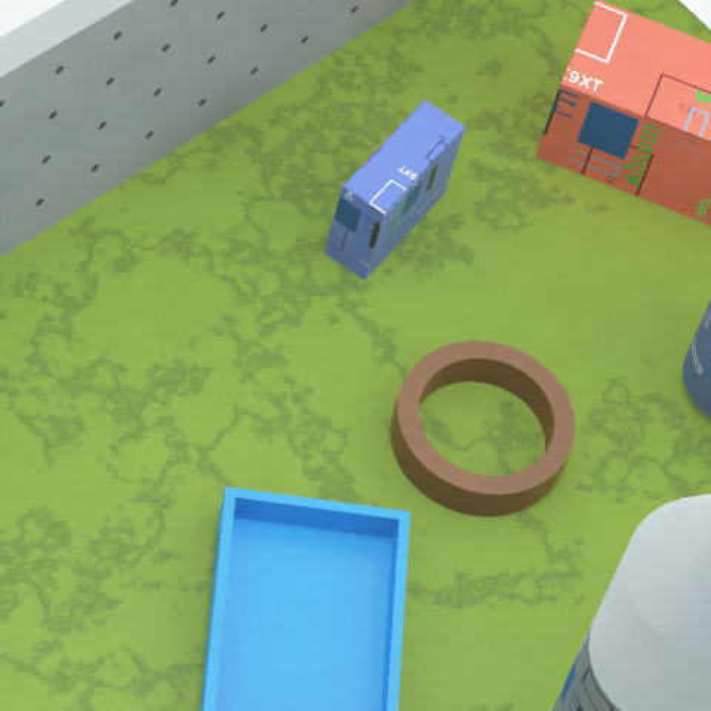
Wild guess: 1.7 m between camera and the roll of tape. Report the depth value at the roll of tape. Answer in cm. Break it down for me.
Real size ~ 9.8 cm
Endpoints: (398, 400), (568, 457)
Size in pixels = sqrt((568 - 398)**2 + (457 - 400)**2) = 179 px
Focal length ~ 3330 px
Depth = focal length * real size / size in pixels = 3330 * 9.8 / 179 = 182.3 cm
